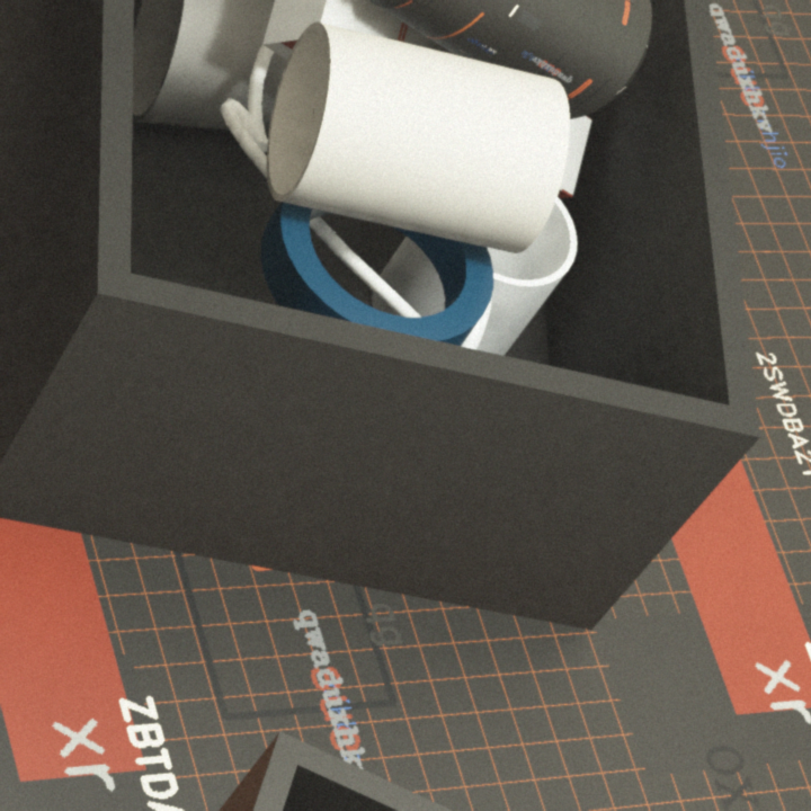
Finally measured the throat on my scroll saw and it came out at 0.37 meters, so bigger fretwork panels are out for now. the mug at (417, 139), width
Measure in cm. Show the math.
Depth ≈ 146.2 cm
Edges: (398, 227), (438, 51)
Span in pixels = √((438 − 398)² + (227 − 51)²) = 180 px
Focal length ≈ 3360 px
Physical span = depth × span in pixels ÷ focal length = 146.2 × 180 ÷ 3360 = 7.8 cm
